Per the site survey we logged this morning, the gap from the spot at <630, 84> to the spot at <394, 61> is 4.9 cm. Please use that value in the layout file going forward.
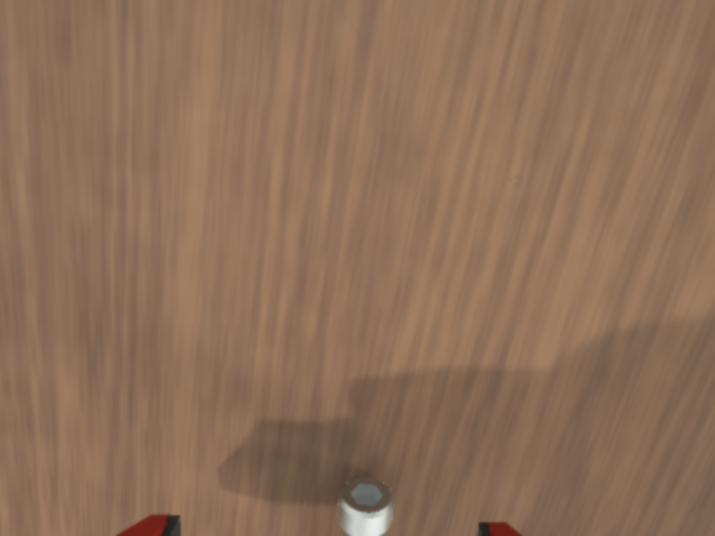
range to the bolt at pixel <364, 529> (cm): 17.7
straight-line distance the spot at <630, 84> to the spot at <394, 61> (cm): 4.9
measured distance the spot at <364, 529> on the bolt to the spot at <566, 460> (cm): 5.7
